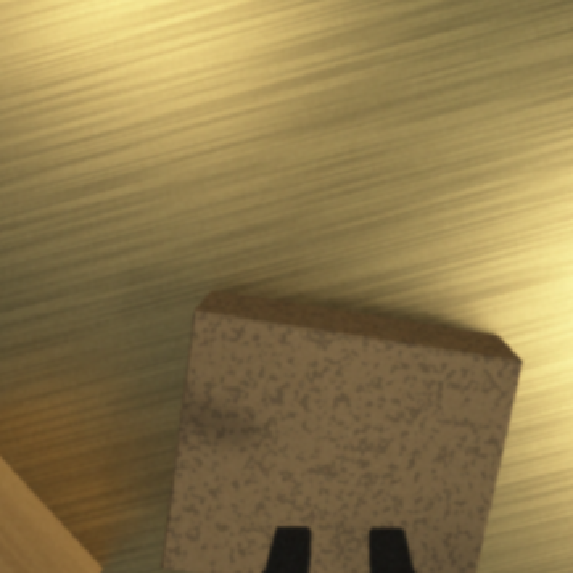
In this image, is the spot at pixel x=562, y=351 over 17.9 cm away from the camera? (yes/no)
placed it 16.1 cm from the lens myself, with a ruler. no
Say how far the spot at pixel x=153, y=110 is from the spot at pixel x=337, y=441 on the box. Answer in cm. 8.9 cm
